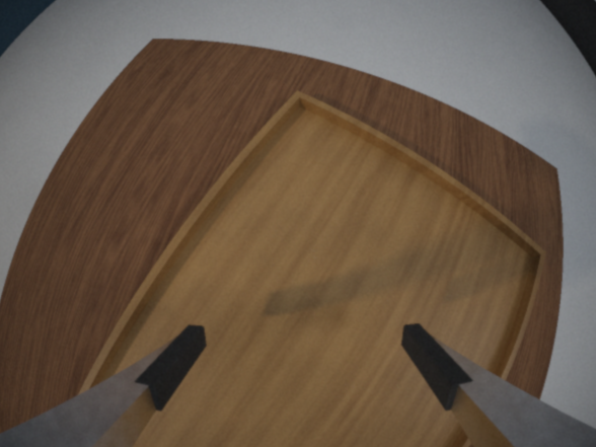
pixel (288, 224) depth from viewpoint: 141 mm
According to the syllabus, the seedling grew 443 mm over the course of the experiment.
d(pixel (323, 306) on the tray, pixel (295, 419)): 58 mm
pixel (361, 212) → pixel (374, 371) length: 82 mm
